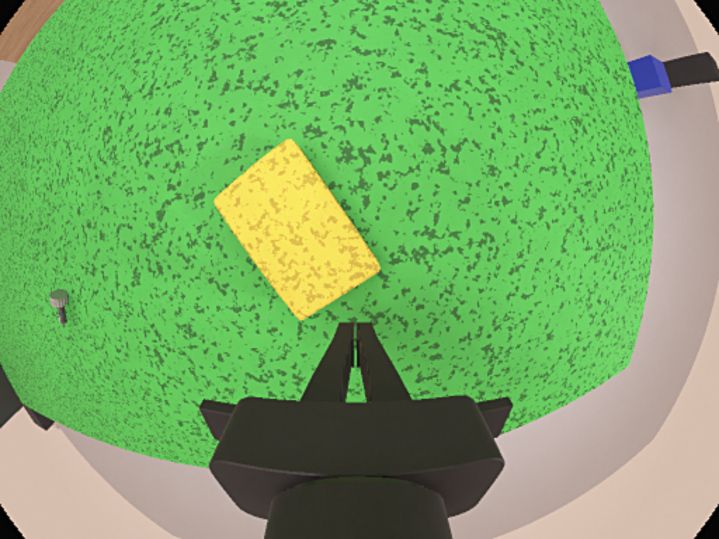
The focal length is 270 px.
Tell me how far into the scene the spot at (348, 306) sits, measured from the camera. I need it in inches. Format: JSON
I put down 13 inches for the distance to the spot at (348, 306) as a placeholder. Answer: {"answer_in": 7.6}
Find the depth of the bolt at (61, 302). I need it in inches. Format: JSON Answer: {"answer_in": 6.7}
